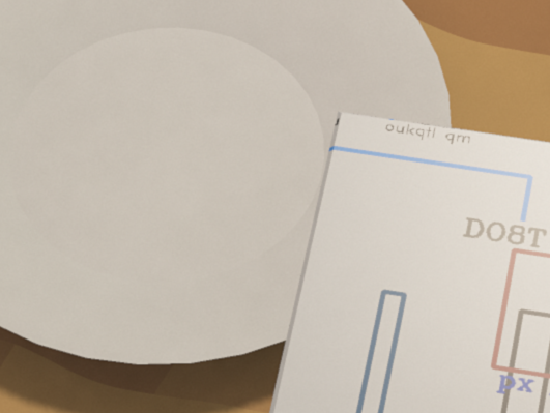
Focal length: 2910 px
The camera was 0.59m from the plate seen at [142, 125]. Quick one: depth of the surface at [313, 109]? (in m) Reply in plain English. 0.592m.
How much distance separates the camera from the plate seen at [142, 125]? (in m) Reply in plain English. 0.59m from the camera.
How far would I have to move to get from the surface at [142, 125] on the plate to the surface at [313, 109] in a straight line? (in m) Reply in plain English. It comes to 0.035m.
